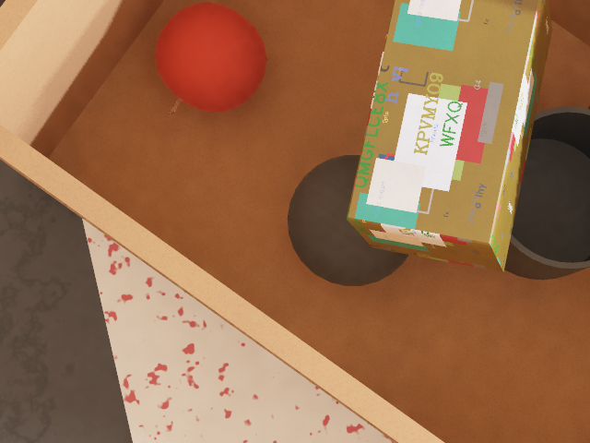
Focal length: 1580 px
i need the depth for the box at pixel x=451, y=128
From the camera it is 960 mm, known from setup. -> 960 mm
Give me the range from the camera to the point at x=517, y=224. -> About 1173 mm
